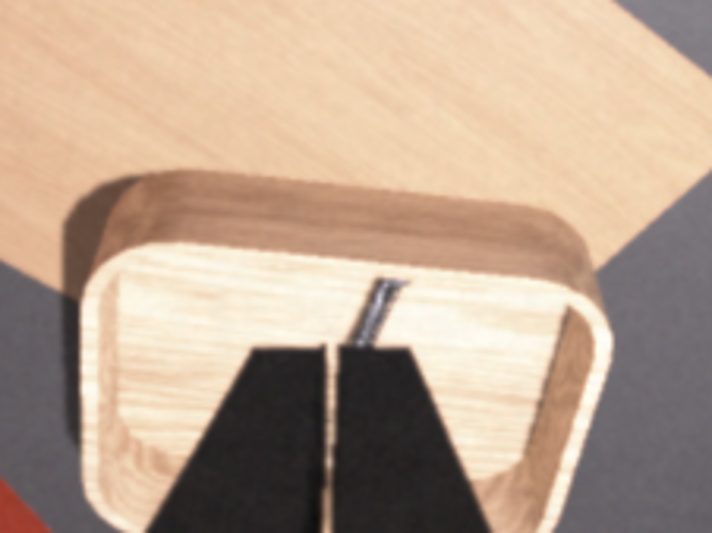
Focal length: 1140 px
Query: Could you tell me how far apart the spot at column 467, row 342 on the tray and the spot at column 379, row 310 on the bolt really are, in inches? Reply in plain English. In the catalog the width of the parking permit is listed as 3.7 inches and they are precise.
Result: The straight-line distance between the spot at column 467, row 342 on the tray and the spot at column 379, row 310 on the bolt is 1.9 inches.
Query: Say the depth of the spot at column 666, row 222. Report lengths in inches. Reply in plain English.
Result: The distance from the camera to the spot at column 666, row 222 is 18.4 inches.
